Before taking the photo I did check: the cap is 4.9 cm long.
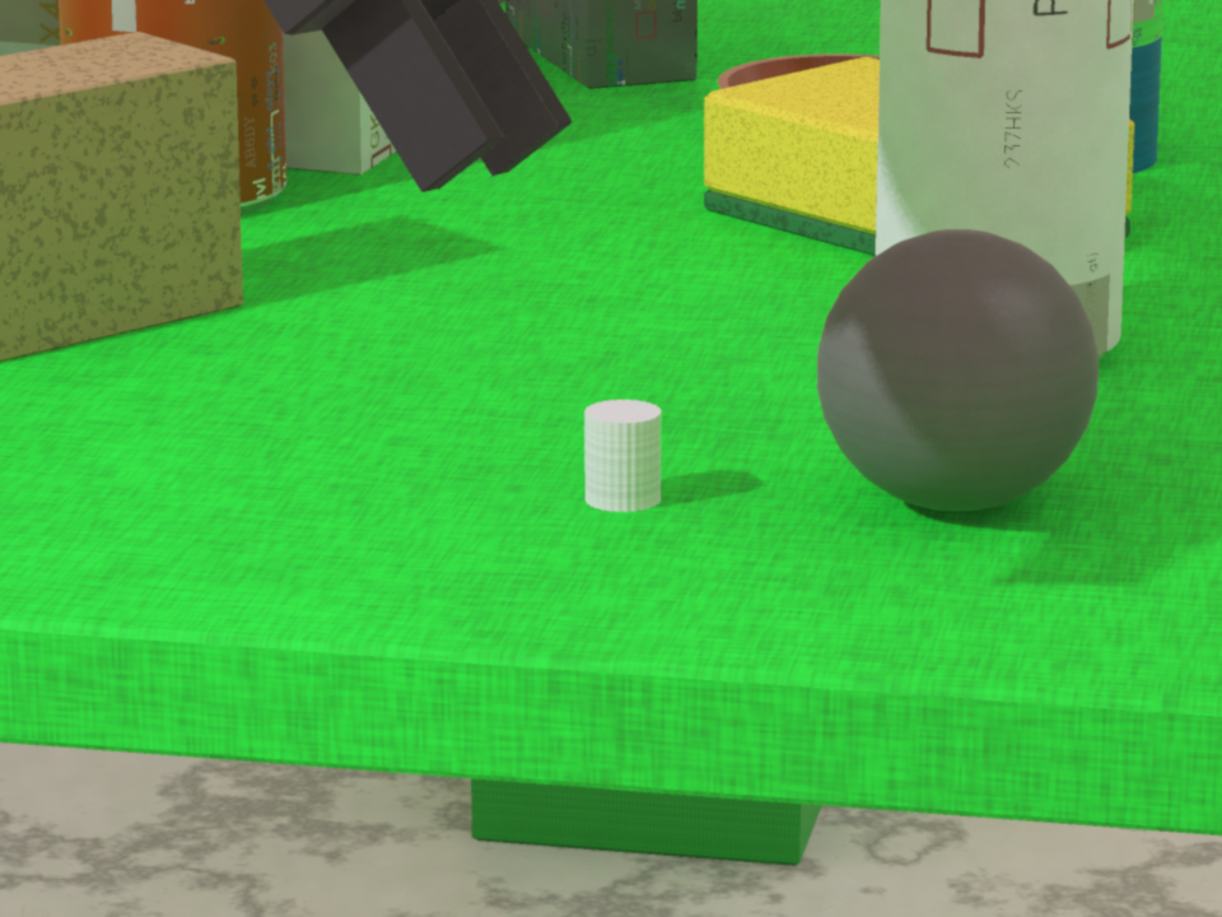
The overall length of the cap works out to 4.9 cm.
